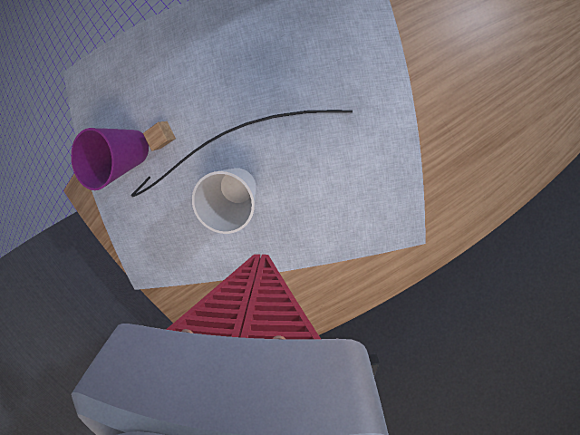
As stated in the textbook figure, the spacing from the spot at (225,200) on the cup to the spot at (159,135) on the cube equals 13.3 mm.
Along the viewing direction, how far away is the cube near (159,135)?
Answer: Approx. 32.7 cm
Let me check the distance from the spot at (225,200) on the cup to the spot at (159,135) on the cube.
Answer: It looks closer to 13.3 cm, so I'd double-check that 13.3 mm.
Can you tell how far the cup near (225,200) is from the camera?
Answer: Approx. 37.8 cm
